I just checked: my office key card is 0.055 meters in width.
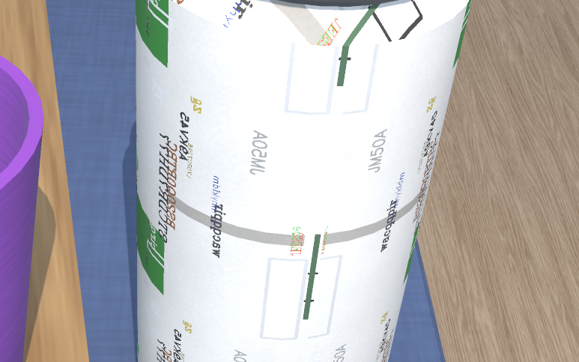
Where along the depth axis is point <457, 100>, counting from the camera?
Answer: Depth: 1.958 meters.
